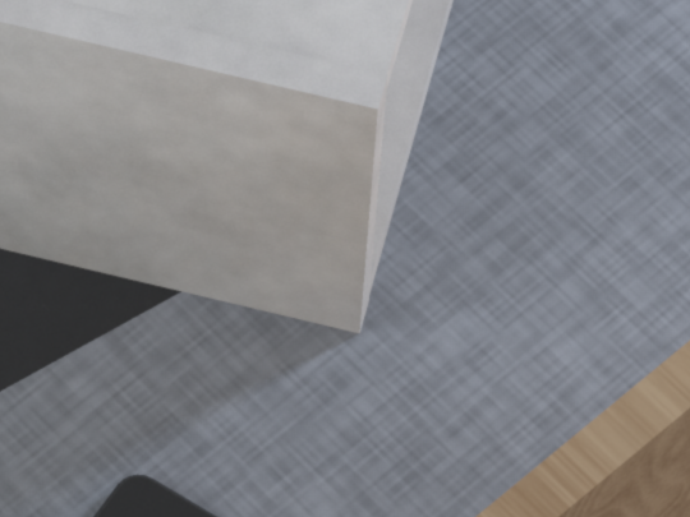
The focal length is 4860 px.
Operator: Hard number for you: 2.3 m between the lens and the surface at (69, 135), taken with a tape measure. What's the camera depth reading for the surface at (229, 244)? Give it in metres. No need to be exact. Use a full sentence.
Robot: The depth of the surface at (229, 244) is 2.4 m.
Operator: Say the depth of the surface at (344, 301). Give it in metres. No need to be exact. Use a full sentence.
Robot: The depth of the surface at (344, 301) is 2.4 m.
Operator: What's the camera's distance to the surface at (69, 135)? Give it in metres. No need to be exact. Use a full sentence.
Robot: Along the camera's viewing axis, the surface at (69, 135) is 2.3 m out.
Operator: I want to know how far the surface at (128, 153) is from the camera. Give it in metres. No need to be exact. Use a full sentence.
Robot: The camera is separated from the surface at (128, 153) by 2.3 m.
